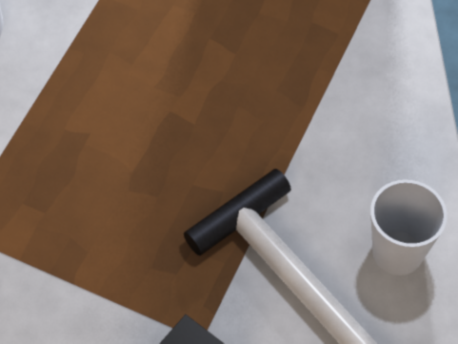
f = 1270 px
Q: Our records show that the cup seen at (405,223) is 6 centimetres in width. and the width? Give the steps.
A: Real size = 6.0 cm (your figure)
So the width is 6.0 cm.
